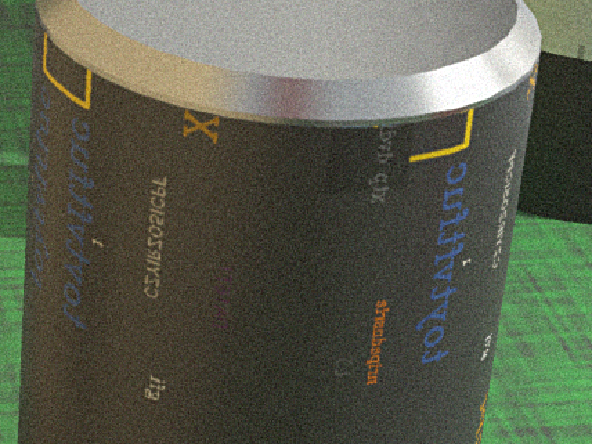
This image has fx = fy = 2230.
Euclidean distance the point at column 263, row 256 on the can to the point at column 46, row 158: 3.8 centimetres
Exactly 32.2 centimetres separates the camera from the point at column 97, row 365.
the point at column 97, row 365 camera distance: 32.2 centimetres
